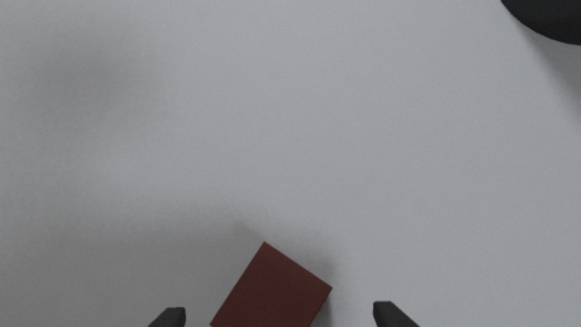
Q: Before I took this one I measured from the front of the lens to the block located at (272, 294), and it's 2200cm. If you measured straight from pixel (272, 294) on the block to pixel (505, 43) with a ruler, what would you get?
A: 16.6cm
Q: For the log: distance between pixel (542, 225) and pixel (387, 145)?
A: 7.5cm
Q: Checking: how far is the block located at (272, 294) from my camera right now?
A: That 2200cm doesn't fit this picture. I'd estimate 13.7cm.
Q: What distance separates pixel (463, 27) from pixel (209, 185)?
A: 14.9cm
